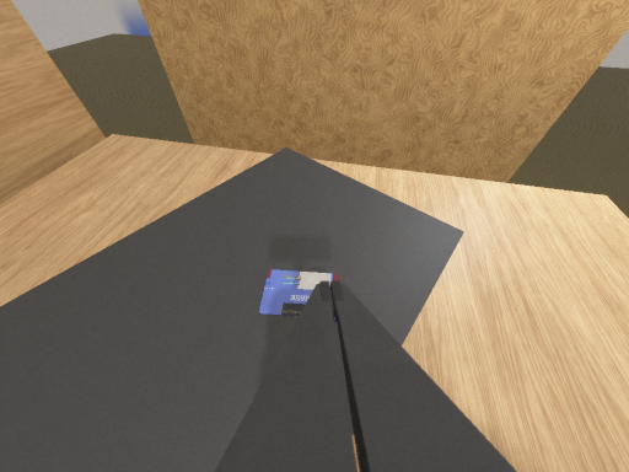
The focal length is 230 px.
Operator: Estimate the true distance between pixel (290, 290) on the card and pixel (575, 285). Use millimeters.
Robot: 332
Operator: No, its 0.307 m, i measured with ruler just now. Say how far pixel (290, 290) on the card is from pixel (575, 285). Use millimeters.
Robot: 307
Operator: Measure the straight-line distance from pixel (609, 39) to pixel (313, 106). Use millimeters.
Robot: 515
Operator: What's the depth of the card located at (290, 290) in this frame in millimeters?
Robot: 242
